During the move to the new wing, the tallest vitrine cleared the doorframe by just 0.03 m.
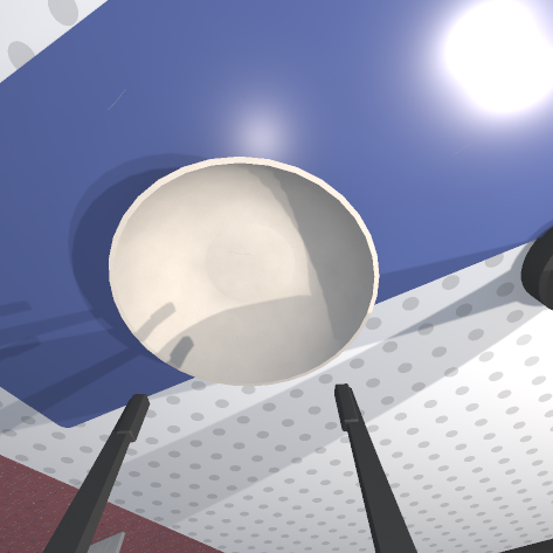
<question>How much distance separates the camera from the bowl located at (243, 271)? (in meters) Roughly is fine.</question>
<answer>Close to 0.23 m.</answer>
